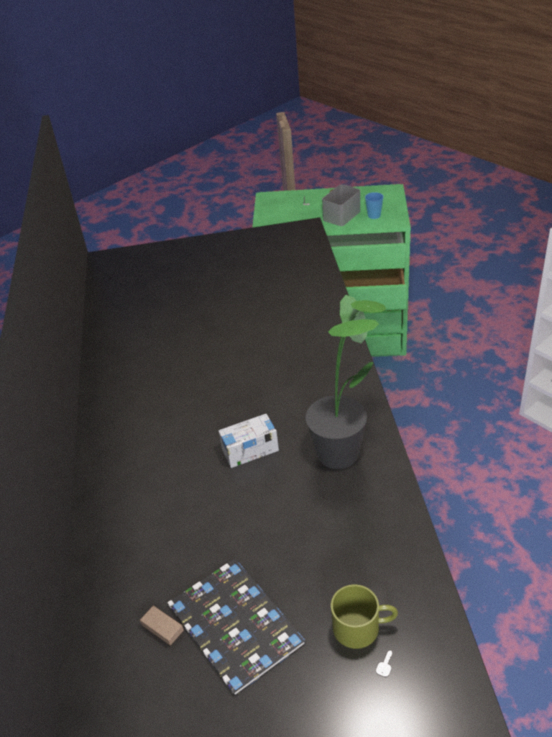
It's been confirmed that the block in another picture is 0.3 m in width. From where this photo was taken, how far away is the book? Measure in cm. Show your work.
Physical span ≈ 16.7 cm
Endpoints: (201, 649), (269, 598)
Span in the image = √((269 - 201)² + (649 - 598)²) = 85 px
Focal length ≈ 790 px
Distance = focal length · physical span / span in the image = 790 · 16.7 / 85 = 155.2 cm
